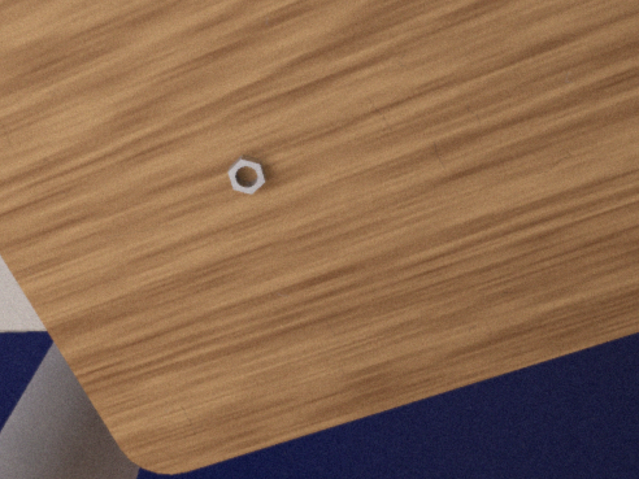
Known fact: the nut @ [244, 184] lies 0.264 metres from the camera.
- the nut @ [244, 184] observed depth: 0.264 metres
